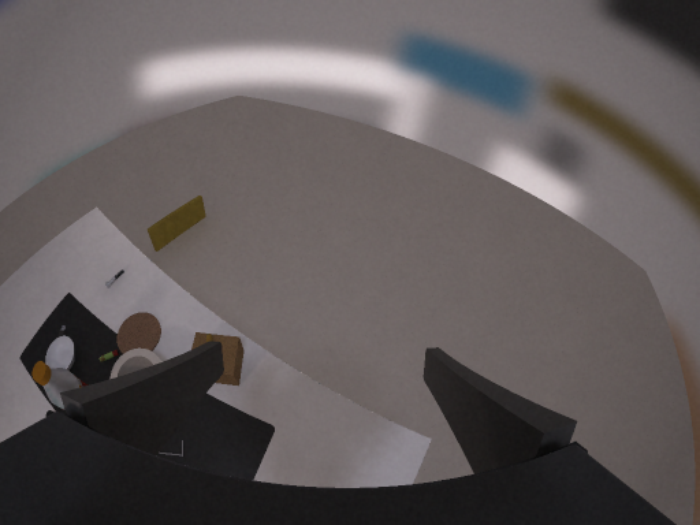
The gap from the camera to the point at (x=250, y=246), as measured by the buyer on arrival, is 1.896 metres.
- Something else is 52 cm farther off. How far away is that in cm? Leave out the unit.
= 241.6
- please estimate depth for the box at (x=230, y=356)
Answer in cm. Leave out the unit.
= 38
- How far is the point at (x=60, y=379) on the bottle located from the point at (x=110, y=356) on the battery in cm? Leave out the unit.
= 15.9
